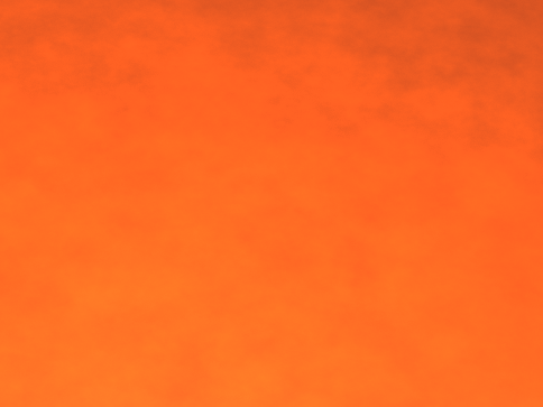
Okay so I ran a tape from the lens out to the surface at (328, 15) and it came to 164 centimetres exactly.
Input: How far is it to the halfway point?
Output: 82 centimetres
